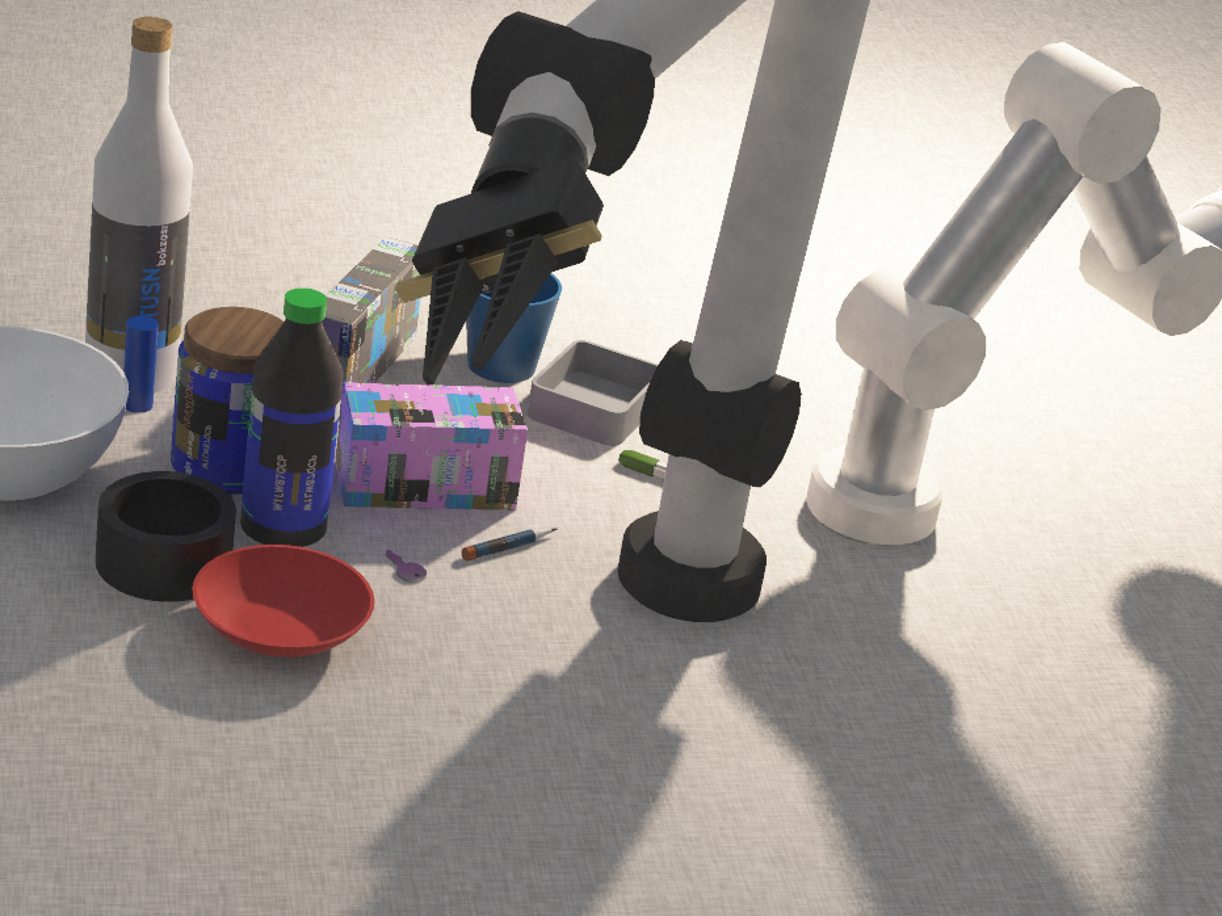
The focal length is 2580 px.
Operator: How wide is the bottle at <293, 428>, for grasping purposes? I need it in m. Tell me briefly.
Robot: The true width of the bottle at <293, 428> is 0.06 meters.
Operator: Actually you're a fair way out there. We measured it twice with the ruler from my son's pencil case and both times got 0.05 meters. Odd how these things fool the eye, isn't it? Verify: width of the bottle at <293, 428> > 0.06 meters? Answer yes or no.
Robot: No
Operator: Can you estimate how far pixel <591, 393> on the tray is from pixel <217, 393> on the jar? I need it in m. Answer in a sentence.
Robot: The Euclidean distance from pixel <217, 393> on the jar to pixel <591, 393> on the tray measures 0.3 meters.
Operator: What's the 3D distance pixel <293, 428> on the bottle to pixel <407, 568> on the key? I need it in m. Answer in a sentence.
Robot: Pixel <293, 428> on the bottle and pixel <407, 568> on the key are 0.11 meters apart.
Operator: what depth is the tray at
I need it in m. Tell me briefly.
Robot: The depth of the tray is 1.7 meters.
